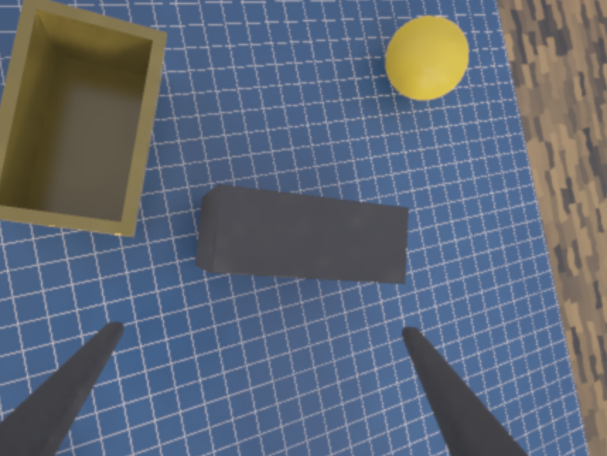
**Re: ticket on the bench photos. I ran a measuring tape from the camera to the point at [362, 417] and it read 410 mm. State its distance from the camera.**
410 mm

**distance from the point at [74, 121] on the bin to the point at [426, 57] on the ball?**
292 mm

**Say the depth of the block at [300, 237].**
299 mm

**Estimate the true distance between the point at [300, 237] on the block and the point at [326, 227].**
20 mm

